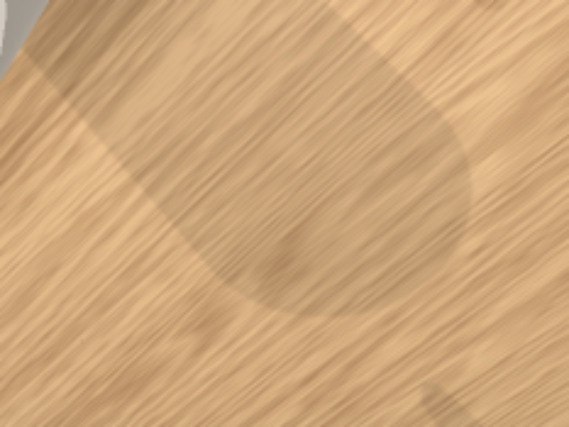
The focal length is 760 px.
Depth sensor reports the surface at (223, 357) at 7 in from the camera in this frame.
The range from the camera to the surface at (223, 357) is 7 in.
